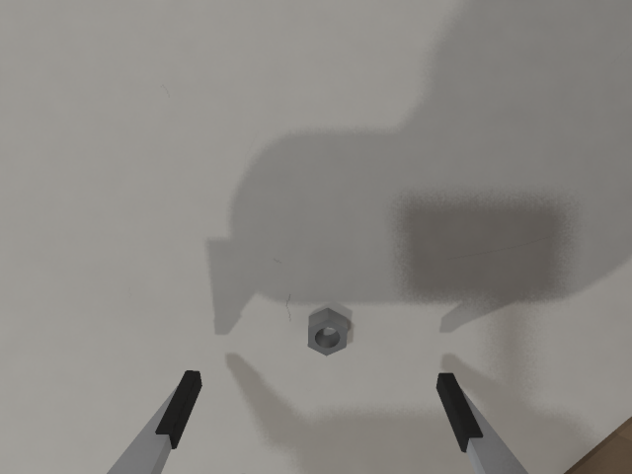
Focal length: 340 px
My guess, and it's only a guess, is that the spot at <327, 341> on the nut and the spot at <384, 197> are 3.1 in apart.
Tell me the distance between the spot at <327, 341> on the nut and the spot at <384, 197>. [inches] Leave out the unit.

2.6

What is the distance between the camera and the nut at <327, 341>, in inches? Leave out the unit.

5.7

